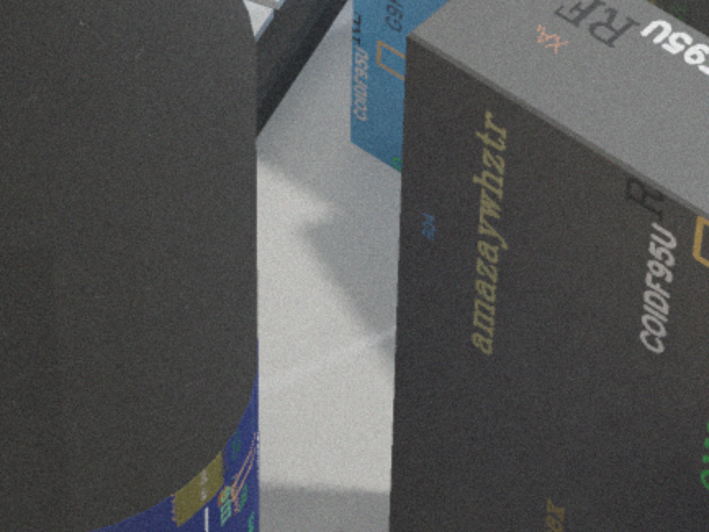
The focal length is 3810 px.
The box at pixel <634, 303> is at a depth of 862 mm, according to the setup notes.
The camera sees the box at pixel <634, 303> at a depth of 862 mm.
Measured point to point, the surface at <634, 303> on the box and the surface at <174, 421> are 126 mm apart.
